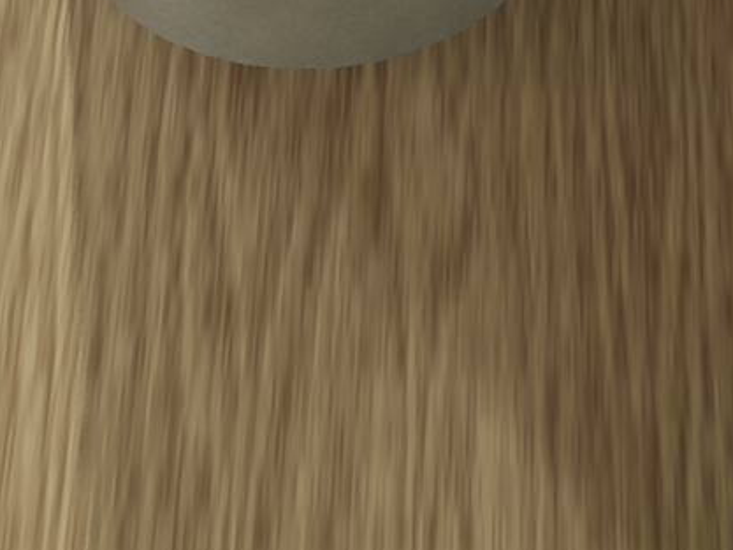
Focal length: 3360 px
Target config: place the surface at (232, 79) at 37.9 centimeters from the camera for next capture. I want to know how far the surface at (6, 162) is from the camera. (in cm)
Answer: 37.9
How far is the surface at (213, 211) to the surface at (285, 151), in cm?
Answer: 1.2
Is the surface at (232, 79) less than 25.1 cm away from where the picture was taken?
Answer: No
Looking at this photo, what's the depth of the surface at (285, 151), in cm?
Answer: 37.8
